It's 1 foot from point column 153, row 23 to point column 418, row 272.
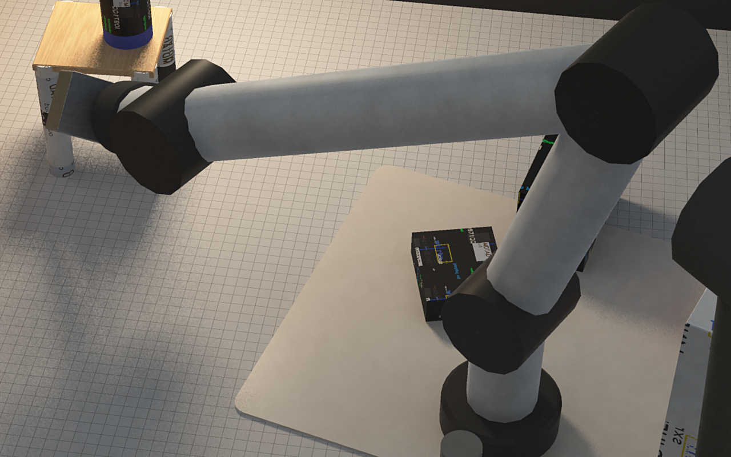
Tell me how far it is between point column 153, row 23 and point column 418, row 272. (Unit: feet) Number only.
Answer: 1
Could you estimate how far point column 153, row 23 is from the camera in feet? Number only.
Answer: 5
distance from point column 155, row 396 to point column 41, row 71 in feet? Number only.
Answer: 1
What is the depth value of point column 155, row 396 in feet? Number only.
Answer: 4
